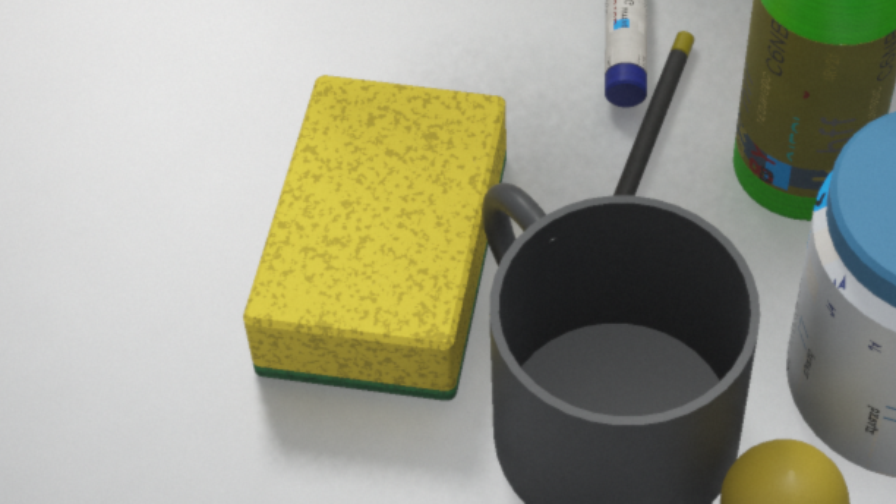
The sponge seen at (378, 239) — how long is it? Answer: 116 millimetres.
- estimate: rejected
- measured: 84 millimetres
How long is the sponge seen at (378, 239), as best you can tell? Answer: 84 millimetres.
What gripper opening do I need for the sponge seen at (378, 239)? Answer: 55 millimetres.
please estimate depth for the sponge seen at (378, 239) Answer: 476 millimetres.
